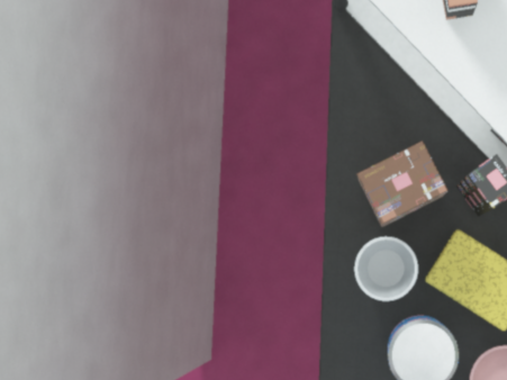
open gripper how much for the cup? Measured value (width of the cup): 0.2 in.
0.2 in can't be right. It looks like about 0.2ft.
